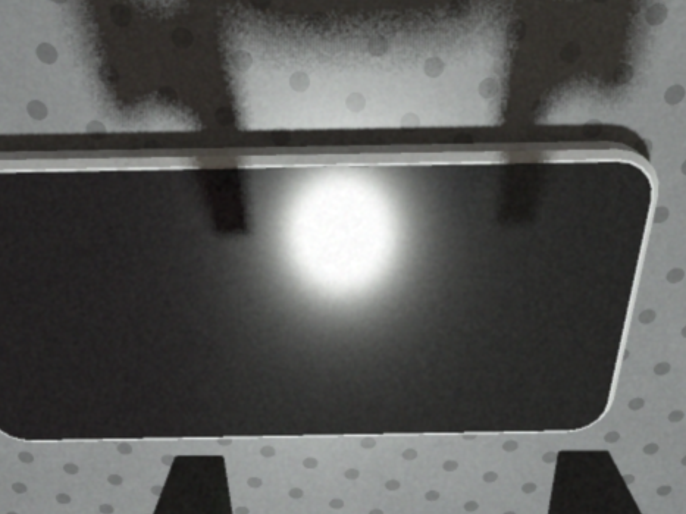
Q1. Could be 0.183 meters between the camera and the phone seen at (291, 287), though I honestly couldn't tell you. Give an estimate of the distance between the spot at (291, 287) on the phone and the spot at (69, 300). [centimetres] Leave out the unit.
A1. 4.8

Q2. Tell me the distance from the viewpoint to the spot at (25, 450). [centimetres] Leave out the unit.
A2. 17.9

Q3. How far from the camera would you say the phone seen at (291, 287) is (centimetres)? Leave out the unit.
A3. 14.7

